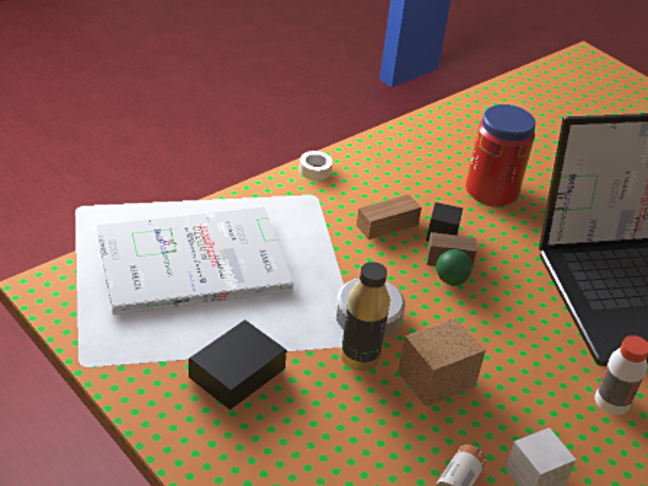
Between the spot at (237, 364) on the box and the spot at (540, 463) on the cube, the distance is 0.353 metres.
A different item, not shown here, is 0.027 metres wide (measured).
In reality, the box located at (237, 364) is 0.097 metres wide.
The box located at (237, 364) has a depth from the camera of 1.155 metres.
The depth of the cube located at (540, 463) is 1.072 metres.
